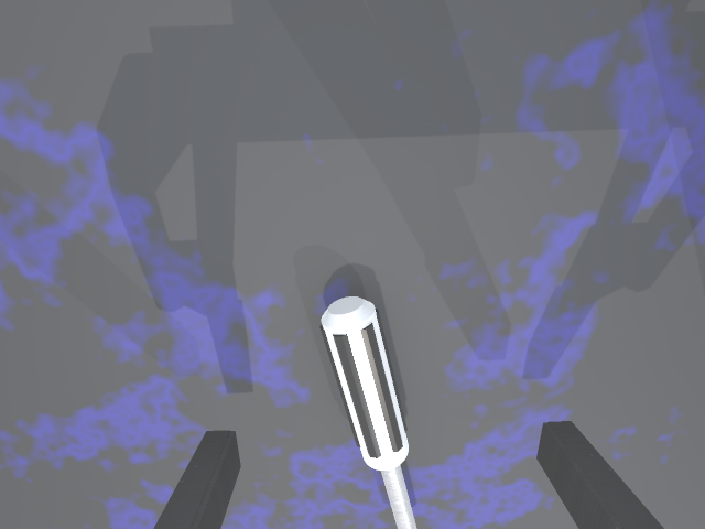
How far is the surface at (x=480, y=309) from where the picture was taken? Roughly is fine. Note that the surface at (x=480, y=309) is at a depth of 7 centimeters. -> 7 centimeters
